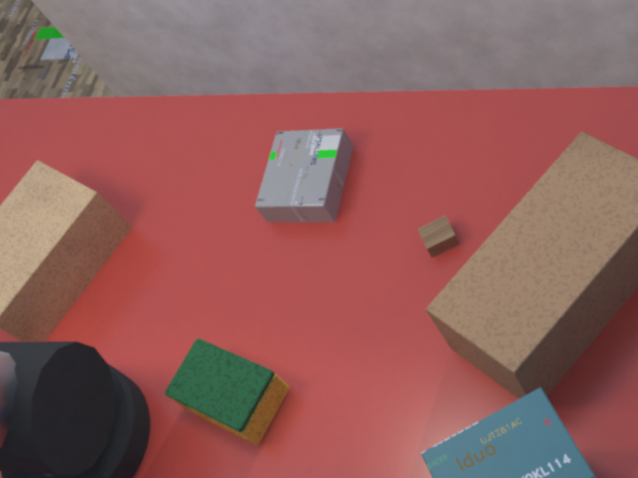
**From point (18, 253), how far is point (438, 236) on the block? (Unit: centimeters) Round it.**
approx. 41 centimeters

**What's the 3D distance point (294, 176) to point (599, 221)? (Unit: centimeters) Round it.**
approx. 30 centimeters

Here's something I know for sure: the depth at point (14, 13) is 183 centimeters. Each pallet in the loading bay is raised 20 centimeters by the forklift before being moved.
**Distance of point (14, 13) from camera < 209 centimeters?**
yes

